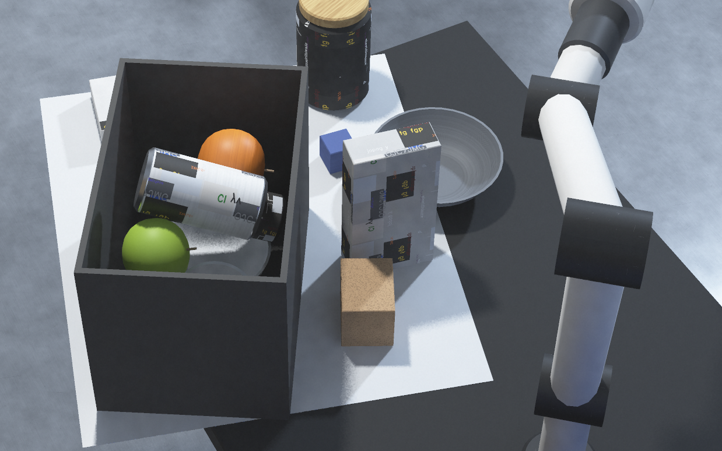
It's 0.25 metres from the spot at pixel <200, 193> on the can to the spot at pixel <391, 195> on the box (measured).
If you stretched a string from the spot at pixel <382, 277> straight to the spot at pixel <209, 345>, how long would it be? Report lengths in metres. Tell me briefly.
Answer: 0.24 metres
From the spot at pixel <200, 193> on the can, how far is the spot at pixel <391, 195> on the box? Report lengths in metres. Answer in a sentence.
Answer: The stated value is 0.25 metres.
